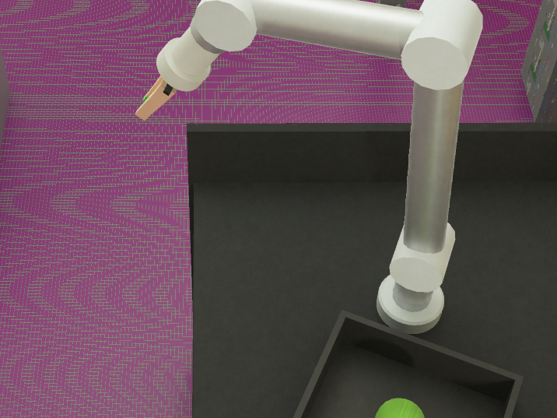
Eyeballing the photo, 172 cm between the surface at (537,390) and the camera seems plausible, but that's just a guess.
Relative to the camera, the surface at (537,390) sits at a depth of 167 cm.
